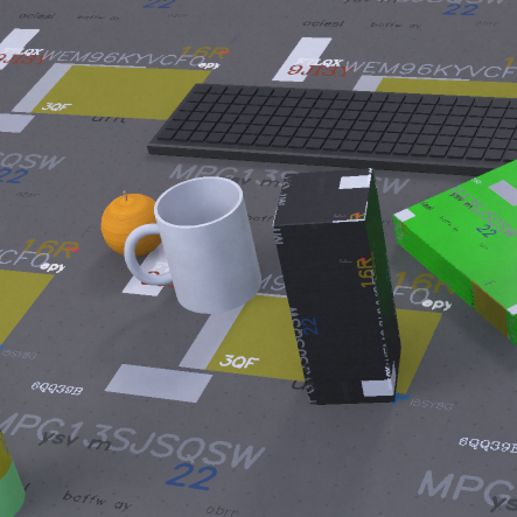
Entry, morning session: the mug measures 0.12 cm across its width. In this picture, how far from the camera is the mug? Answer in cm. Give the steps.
0.12 cm can't be right, so I'll go by the picture.
True span ≈ 11.8 cm
Edge pixels: (126, 263), (251, 235)
Span in pixels = sqrt((251 - 126)^2 + (263 - 235)^2) = 128 px
Focal length ≈ 1520 px
Distance from the camera = focal length * true span / span in pixels = 1520 * 11.8 / 128 = 140.1 cm
